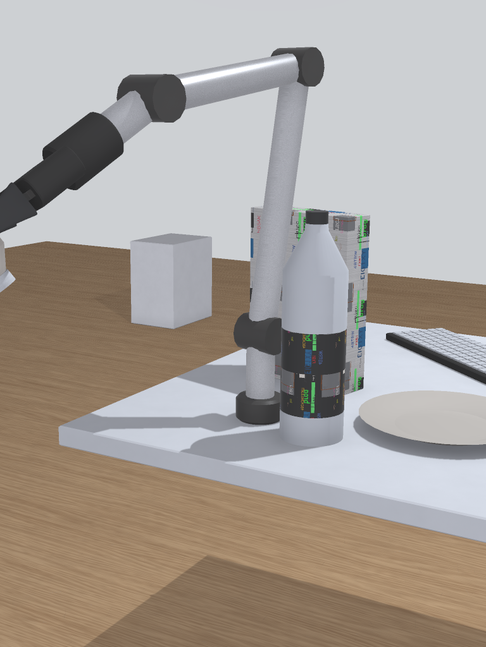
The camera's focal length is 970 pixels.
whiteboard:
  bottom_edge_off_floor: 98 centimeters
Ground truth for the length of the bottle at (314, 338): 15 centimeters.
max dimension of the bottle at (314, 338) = 15 centimeters.
